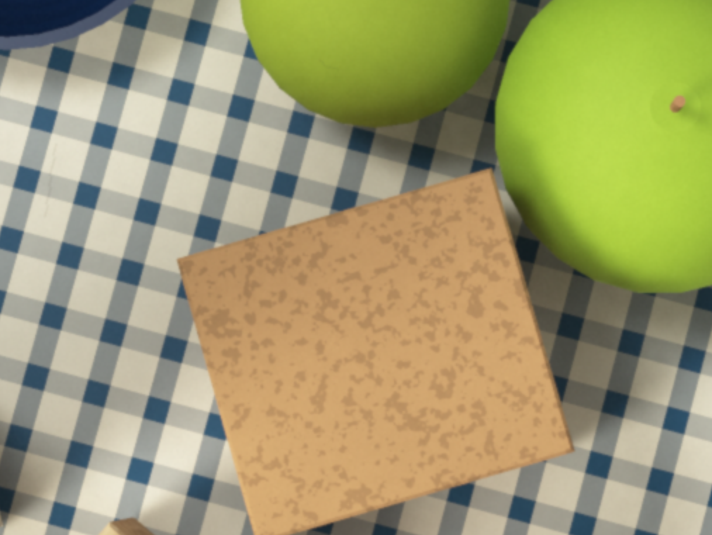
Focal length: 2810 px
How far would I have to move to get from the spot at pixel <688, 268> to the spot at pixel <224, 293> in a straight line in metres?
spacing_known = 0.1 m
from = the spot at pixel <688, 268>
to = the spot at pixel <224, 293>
0.1
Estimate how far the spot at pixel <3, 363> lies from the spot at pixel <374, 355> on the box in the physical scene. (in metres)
0.109
